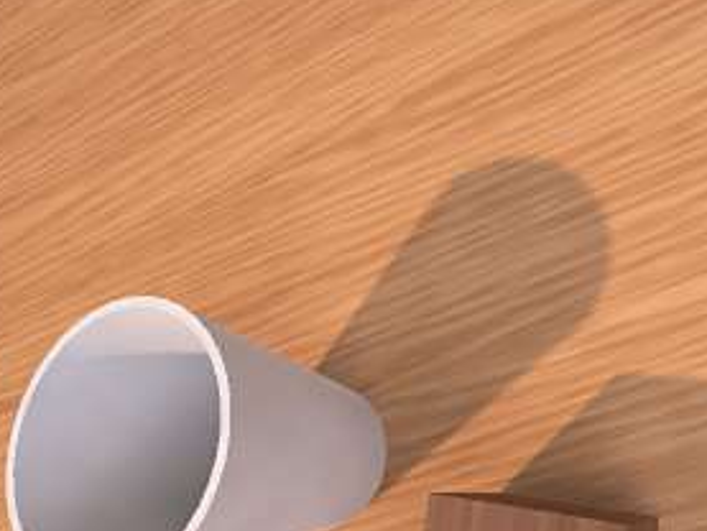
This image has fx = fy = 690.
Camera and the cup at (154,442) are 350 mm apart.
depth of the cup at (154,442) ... 350 mm.
